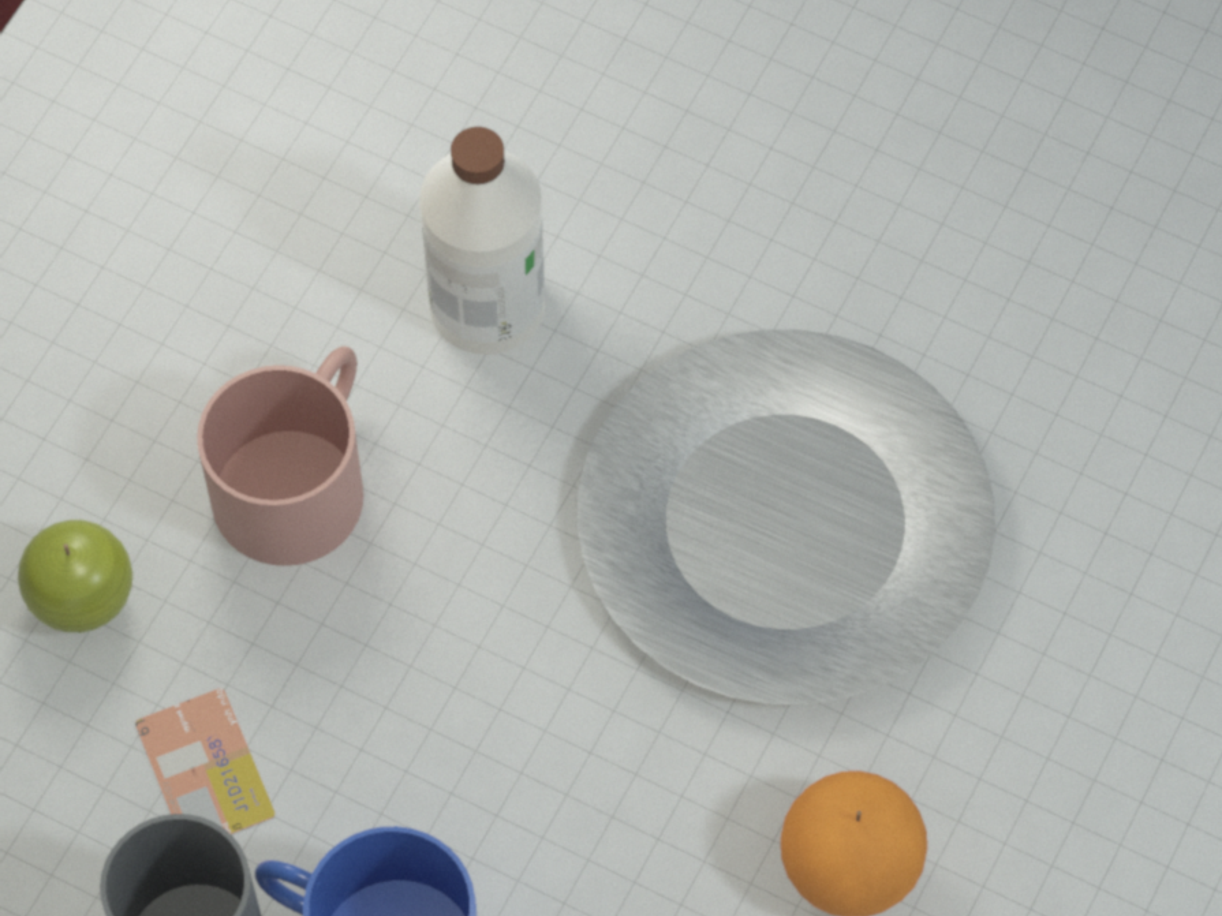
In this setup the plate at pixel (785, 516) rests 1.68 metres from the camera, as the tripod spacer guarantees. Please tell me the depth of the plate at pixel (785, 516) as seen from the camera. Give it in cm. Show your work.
Distance from the camera ≈ 168.0 cm (given)
There's nothing to calculate: the depth is 168.0 cm.
